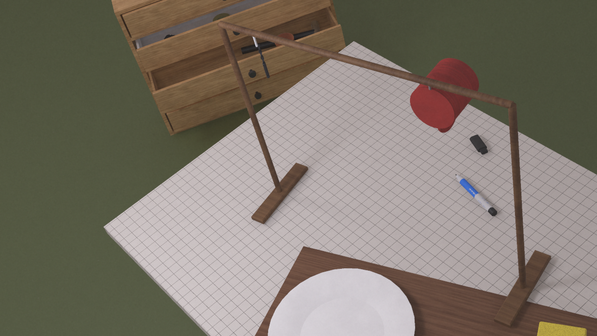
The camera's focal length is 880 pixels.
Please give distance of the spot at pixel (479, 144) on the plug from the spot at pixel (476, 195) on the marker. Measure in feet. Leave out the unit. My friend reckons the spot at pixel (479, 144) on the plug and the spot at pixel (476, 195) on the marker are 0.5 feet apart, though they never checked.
0.4
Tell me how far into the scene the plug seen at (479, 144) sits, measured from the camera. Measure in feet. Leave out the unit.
5.8
